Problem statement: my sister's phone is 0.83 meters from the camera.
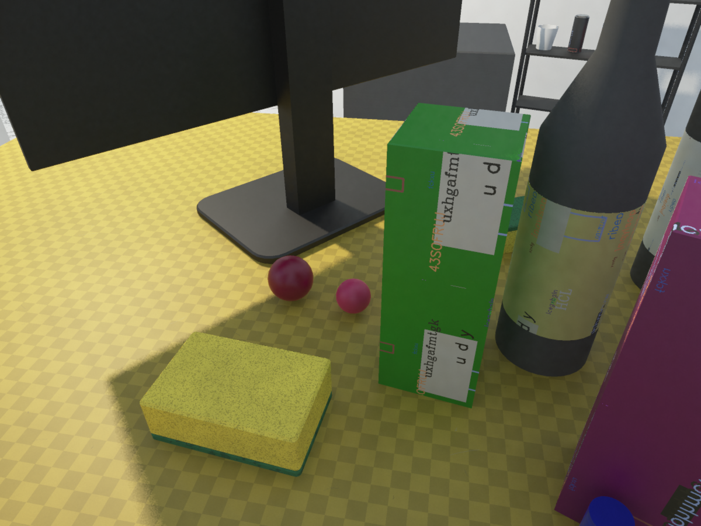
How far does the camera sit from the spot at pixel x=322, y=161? 0.584 meters
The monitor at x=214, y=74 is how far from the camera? 0.481 meters
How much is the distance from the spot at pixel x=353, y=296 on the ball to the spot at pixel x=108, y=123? 0.258 meters
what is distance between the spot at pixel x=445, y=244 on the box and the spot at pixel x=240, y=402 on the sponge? 0.169 meters
